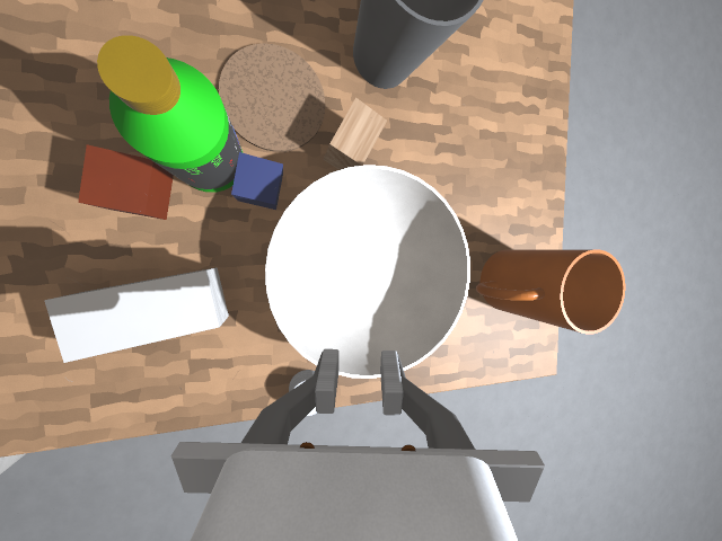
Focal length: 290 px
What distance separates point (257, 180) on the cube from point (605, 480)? 2284 millimetres.
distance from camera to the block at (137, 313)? 228 millimetres.
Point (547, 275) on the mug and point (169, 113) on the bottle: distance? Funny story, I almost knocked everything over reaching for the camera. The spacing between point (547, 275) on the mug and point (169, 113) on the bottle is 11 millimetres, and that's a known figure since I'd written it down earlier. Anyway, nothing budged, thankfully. It looks closer to 311 millimetres, so I'd double-check that 11 millimetres.
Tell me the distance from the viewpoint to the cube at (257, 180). 249 millimetres.
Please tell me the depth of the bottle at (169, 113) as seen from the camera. 156 millimetres.
